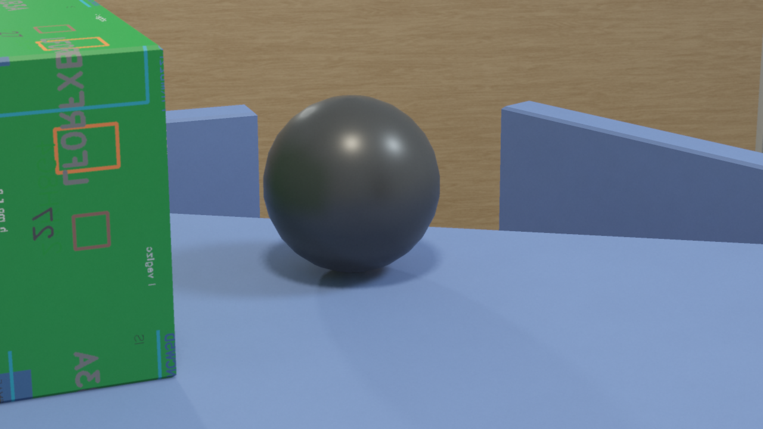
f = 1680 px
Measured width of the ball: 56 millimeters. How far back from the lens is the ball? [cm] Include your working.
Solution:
Physical size = 5.6 cm (as stated)
Opposite edges: (263, 184), (439, 184)
Size in the image = 439 − 263 = 176 px
Depth = focal length × physical size / size in the image = 1680 × 5.6 / 176 = 53.5 cm
